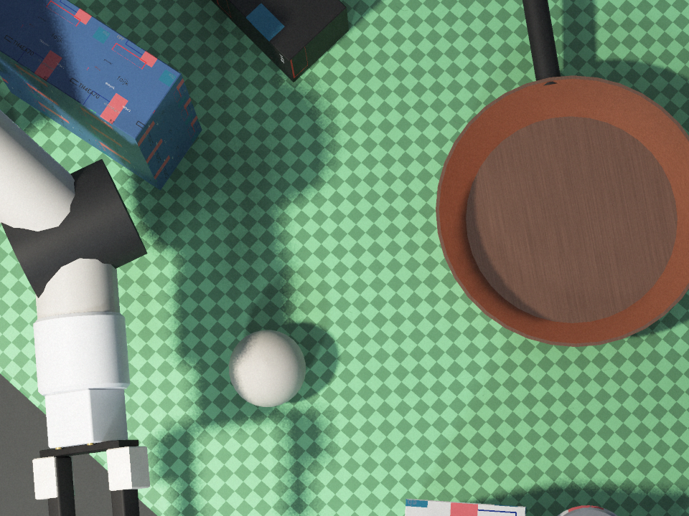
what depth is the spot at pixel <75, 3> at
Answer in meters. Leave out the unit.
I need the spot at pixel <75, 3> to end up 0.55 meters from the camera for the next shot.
2.31
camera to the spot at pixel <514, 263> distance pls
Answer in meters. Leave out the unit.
2.25
